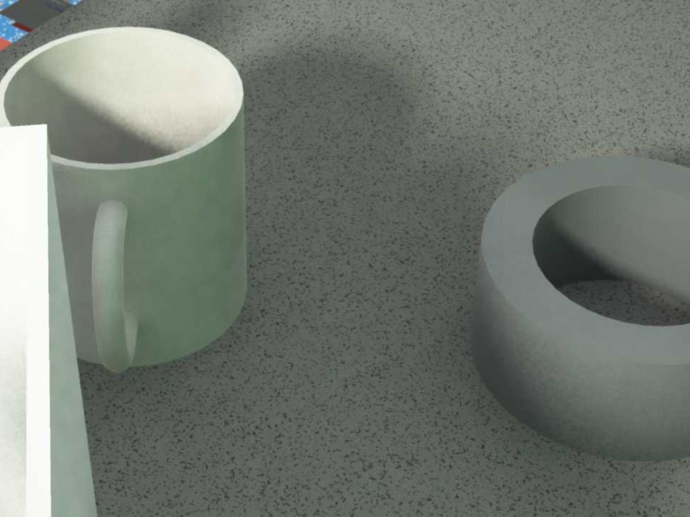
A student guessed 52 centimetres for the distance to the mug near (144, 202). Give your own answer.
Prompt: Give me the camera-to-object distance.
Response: 48.6 centimetres.

